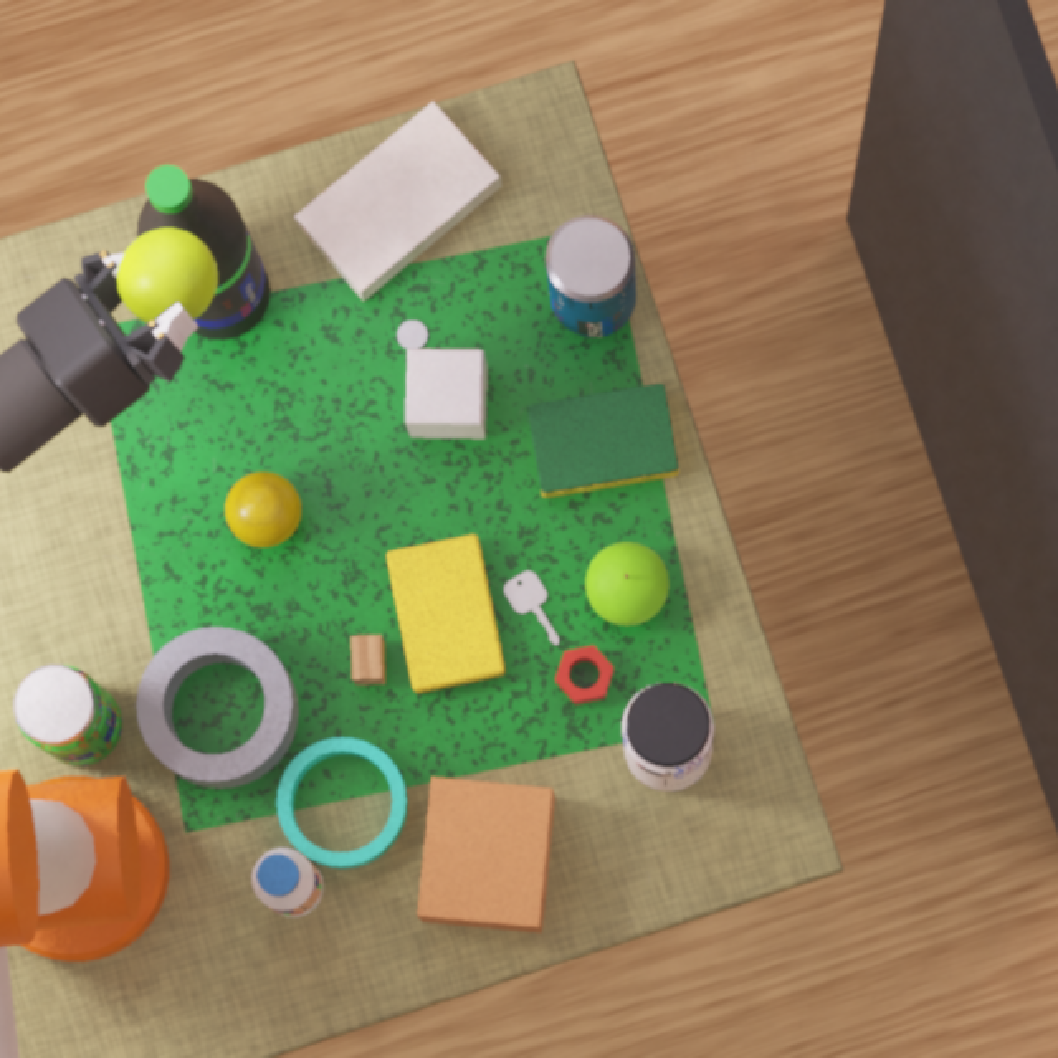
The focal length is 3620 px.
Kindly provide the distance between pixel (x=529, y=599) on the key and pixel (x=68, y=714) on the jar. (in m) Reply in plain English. Roughly 0.36 m.
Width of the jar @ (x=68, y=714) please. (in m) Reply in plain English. 0.06 m wide.
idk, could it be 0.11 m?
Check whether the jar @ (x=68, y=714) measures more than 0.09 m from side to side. No
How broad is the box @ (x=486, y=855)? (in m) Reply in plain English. 0.09 m or so.
